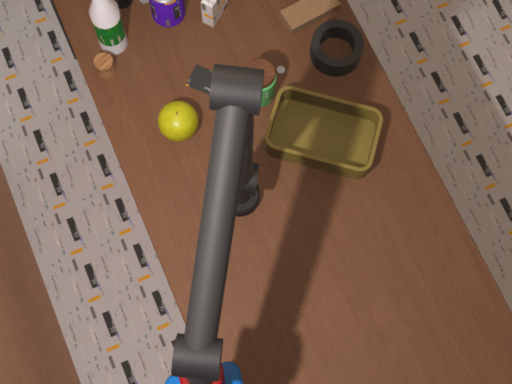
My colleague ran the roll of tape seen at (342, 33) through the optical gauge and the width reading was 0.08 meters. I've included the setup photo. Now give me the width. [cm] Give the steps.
Physical size = 8.0 cm, as given
There's nothing to calculate: the width is 8.0 cm.
